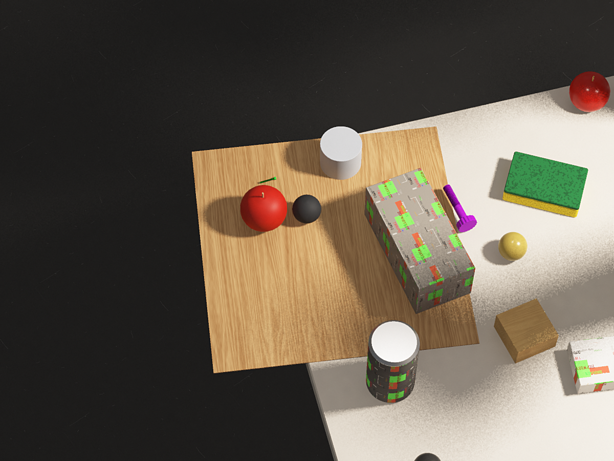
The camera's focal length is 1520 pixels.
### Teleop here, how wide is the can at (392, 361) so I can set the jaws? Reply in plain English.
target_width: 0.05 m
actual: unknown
Close to 0.06 m.

